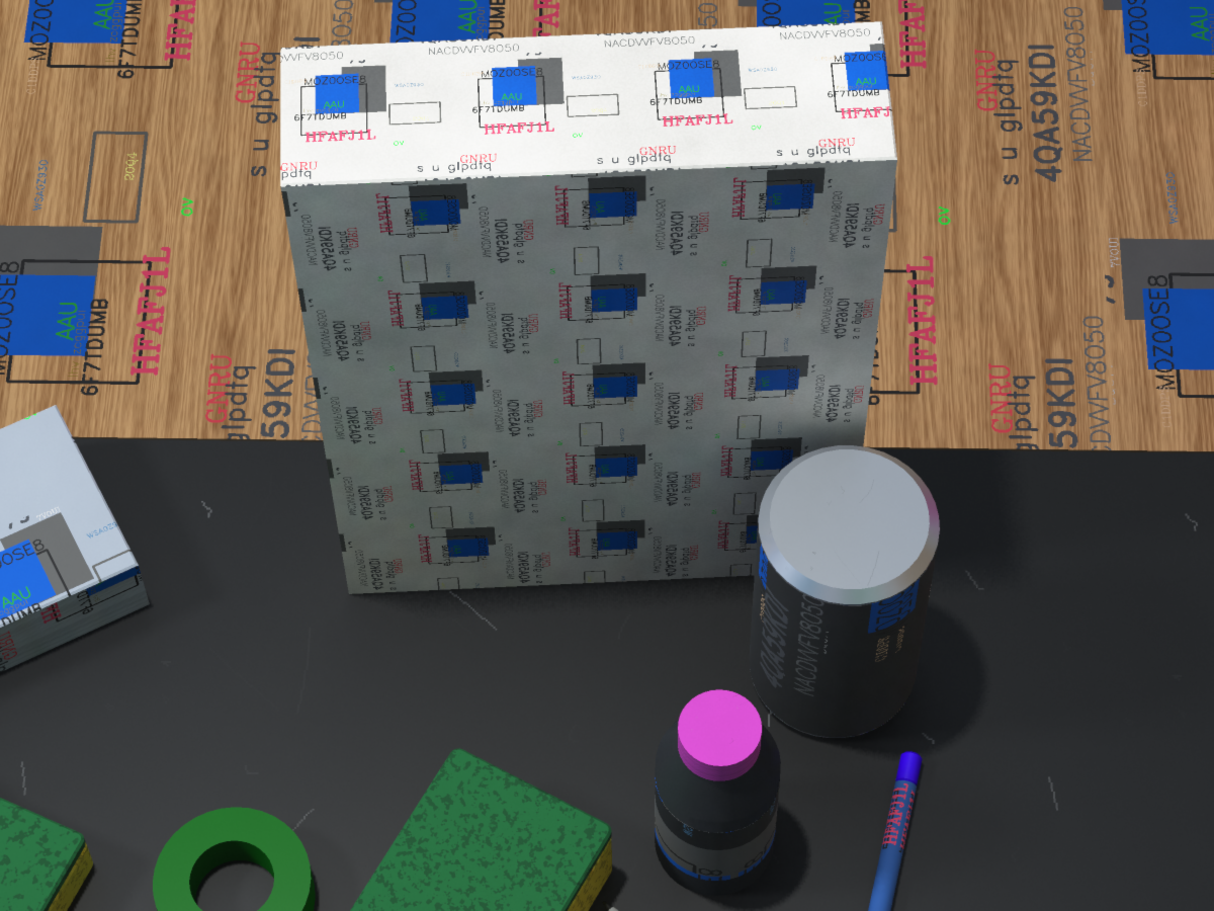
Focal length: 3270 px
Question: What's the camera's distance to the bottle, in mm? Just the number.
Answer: 1179

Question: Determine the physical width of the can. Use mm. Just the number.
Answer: 64

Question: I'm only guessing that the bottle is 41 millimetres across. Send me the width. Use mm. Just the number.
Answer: 45

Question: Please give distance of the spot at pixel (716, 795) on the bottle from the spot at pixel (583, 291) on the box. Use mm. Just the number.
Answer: 193

